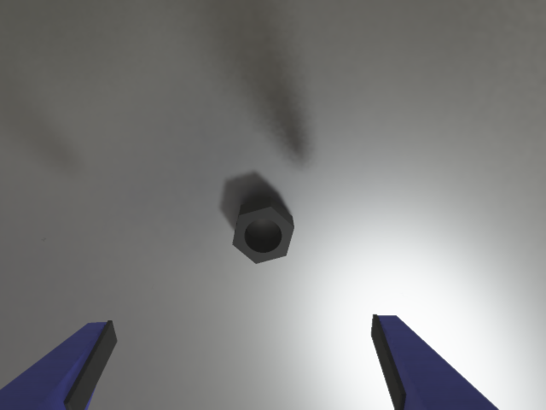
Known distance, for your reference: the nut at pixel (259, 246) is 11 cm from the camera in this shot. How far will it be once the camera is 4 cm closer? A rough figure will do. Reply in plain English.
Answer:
It works out to 7 cm.
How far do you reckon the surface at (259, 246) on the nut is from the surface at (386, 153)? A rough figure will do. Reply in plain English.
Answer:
Straight line: 4 cm.
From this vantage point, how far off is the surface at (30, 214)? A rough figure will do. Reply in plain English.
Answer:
The depth is 11 cm.
